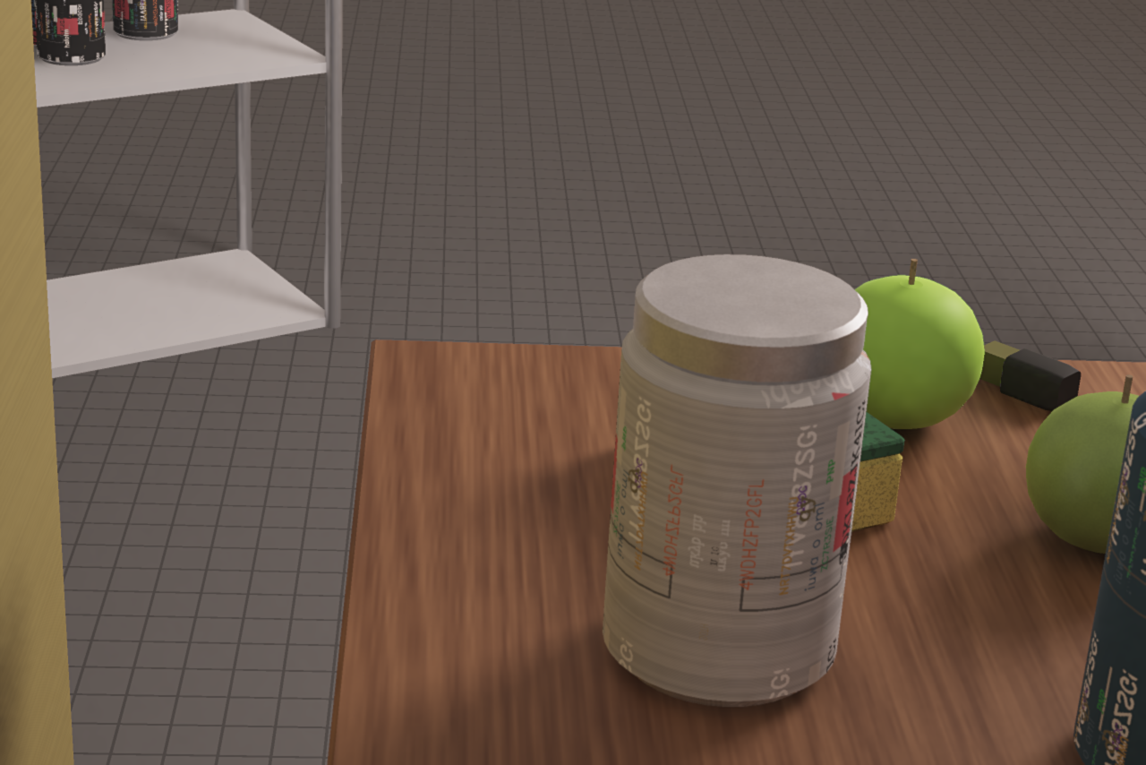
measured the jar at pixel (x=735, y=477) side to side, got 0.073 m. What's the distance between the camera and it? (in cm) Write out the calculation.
Real size ≈ 7.3 cm (your figure)
Opposite edges: (614, 471), (855, 490)
Apparent size = √((855 − 614)² + (490 − 471)²) = 242 px
Focal length ≈ 2080 px
Depth = focal length × real size / apparent size = 2080 × 7.3 / 242 = 62.7 cm
